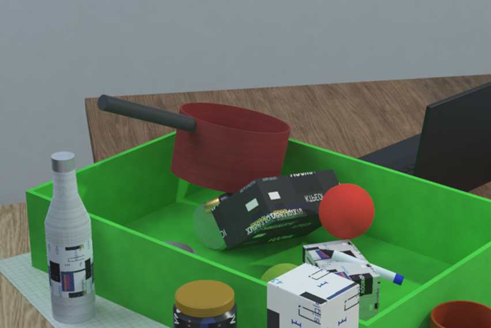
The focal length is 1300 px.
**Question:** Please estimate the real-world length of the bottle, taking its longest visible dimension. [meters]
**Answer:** 0.24

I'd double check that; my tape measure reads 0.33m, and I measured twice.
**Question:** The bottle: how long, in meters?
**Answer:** 0.33

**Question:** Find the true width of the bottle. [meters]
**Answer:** 0.08

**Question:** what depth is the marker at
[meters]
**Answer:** 2.45

